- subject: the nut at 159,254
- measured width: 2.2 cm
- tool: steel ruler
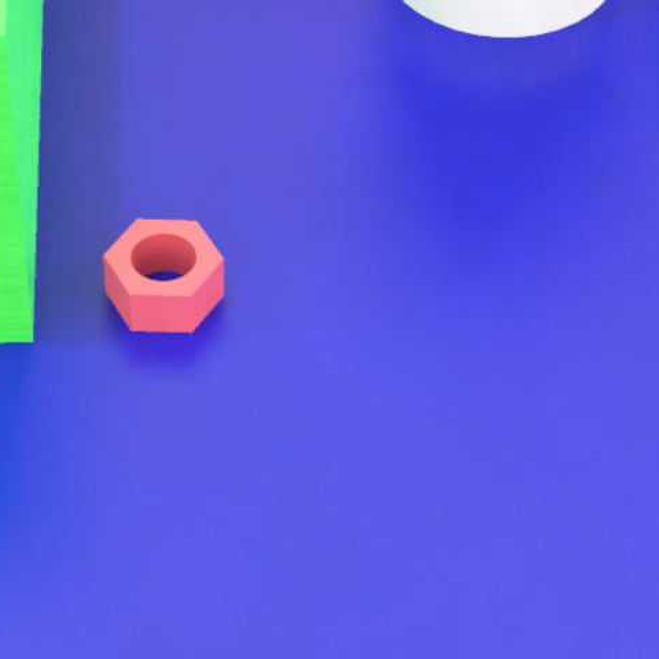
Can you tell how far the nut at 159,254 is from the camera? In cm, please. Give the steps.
Physical size ≈ 2.2 cm (given)
Edge pixels: (105, 275), (223, 275)
Size in pixels = 223 - 105 = 118 px
Focal length ≈ 2630 px
Depth = focal length · physical size / size in pixels = 2630 · 2.2 / 118 = 49.0 cm
